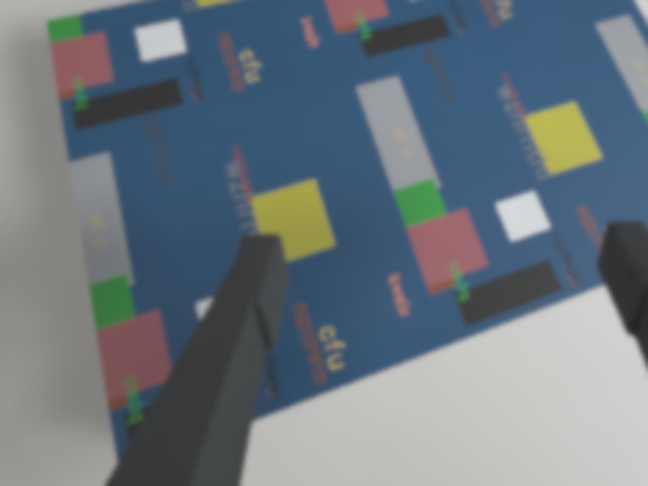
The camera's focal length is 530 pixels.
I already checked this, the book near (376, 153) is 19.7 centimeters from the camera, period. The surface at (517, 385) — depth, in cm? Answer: Approx. 20.2 centimeters.
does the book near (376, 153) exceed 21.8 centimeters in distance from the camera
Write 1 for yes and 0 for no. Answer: 0
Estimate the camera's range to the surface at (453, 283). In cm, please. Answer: Approx. 18.6 centimeters.
